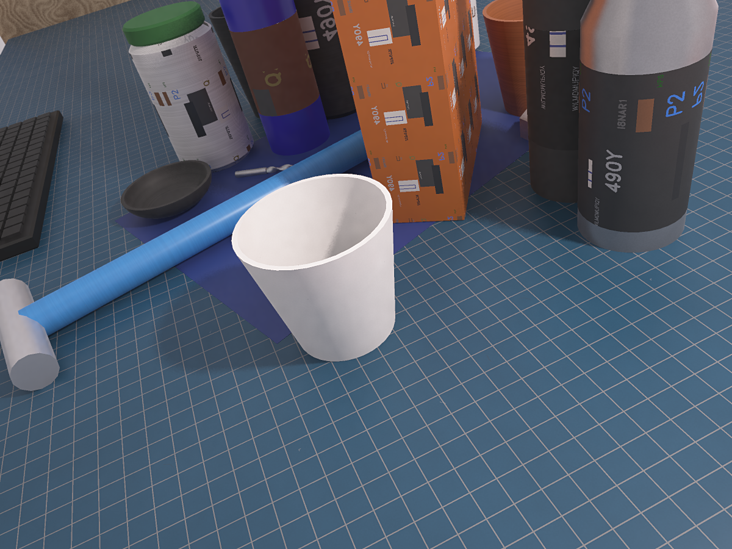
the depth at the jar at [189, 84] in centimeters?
Roughly 49.3 cm.
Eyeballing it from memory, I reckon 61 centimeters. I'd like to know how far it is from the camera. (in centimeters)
About 49.3 cm.
